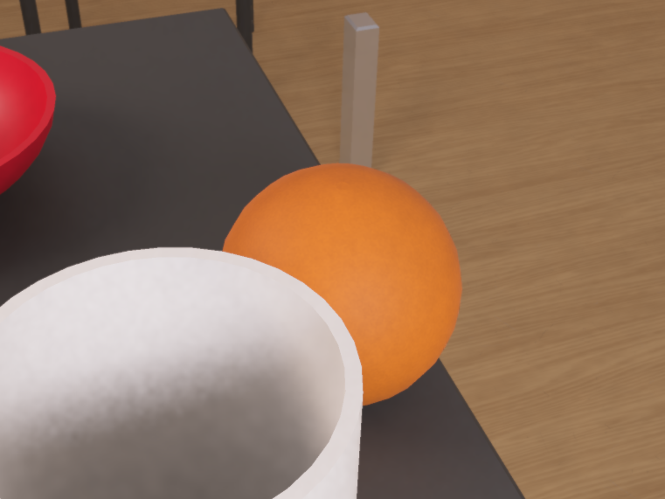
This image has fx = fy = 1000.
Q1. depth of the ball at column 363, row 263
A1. Somewhere near 9.6 inches.

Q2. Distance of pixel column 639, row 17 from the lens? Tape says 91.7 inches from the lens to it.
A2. The stated value is 91.7 inches.

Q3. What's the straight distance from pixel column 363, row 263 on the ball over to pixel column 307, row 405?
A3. 1.9 inches

